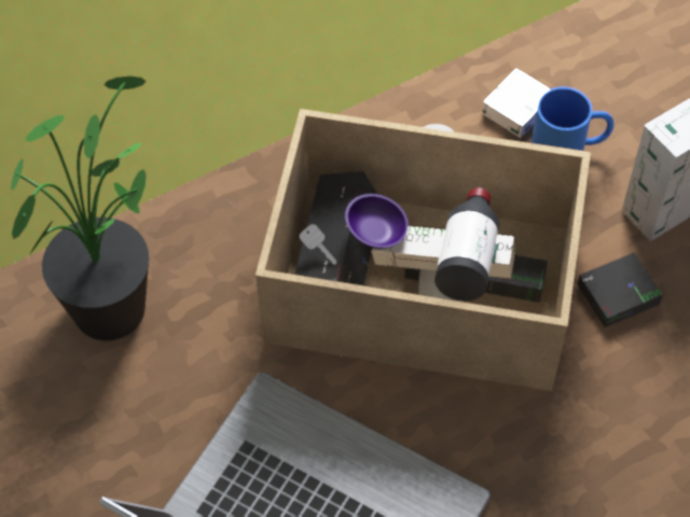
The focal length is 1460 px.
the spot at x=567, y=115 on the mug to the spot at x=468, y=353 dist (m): 0.42
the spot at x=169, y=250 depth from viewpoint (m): 1.99
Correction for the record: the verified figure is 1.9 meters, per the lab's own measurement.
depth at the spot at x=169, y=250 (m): 1.9
